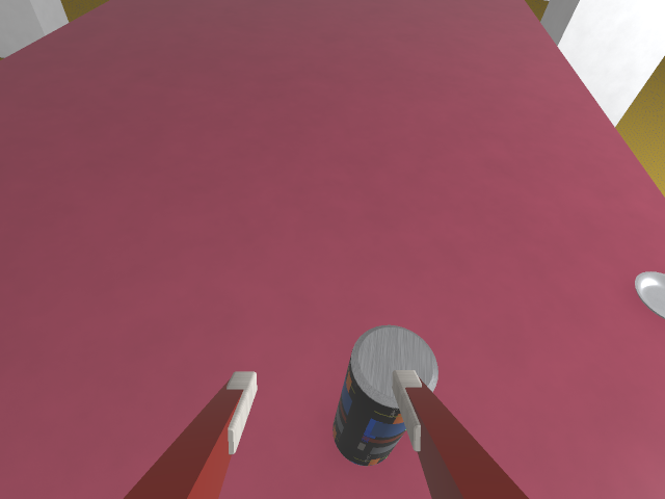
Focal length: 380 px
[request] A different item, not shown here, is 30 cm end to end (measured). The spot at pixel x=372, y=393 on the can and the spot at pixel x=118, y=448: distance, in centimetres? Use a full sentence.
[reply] Taking depth into account, the spot at pixel x=372, y=393 on the can and the spot at pixel x=118, y=448 are 22.3cm apart.
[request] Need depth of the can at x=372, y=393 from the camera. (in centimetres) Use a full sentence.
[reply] Measured from the camera, the can at x=372, y=393 is 21.7cm away.
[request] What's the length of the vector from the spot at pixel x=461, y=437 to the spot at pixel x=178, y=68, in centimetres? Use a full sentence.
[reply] Going straight from the spot at pixel x=461, y=437 to the spot at pixel x=178, y=68 covers 83.8cm.
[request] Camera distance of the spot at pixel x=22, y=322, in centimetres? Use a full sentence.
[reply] The depth of the spot at pixel x=22, y=322 is 36.8cm.
